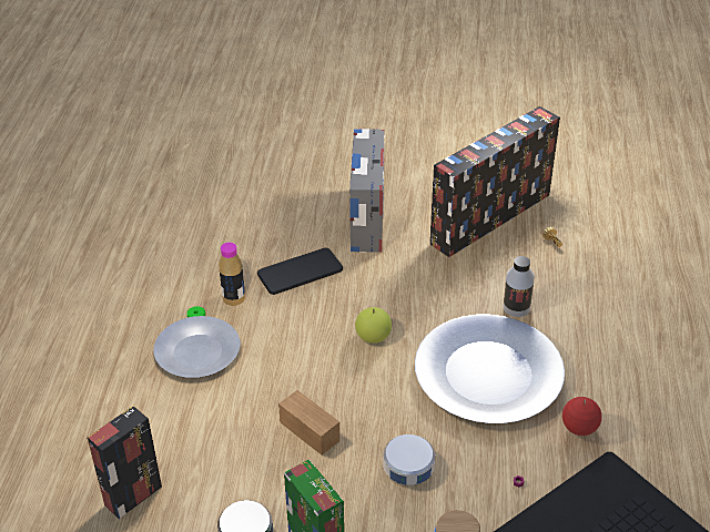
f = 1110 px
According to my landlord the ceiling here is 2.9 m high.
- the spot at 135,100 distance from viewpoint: 2.68 m
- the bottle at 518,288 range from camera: 2.06 m
